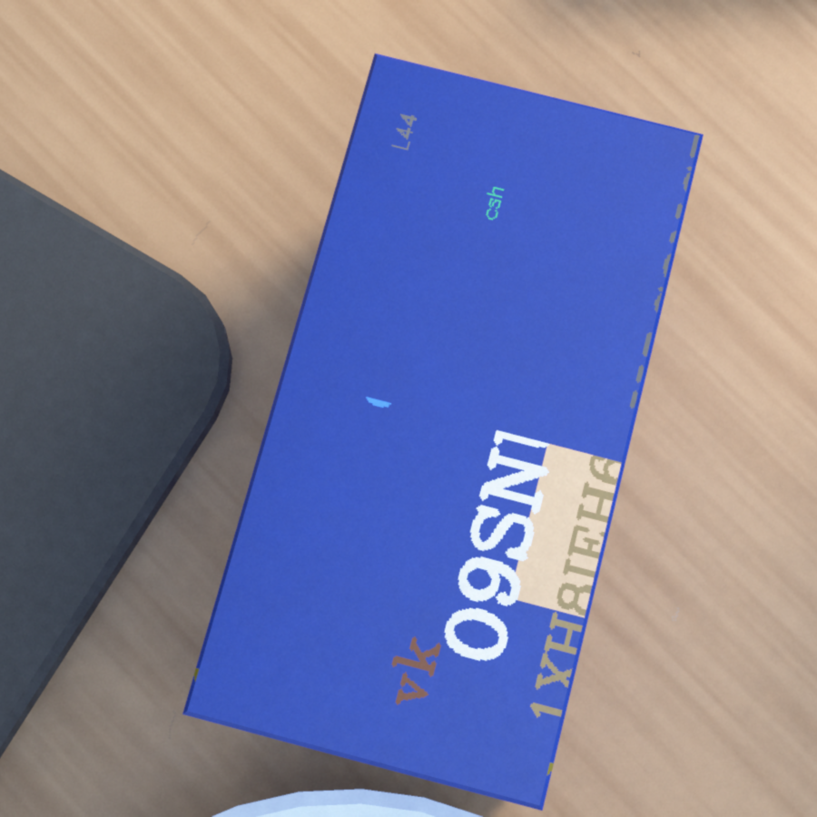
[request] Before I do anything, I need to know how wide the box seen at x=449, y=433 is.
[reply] approximately 2.6 inches
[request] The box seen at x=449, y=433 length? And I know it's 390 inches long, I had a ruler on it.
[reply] Roughly 5.3 inches. The 390 inches figure must have the wrong number or unit.
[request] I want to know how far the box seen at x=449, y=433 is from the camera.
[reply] approximately 11.2 inches
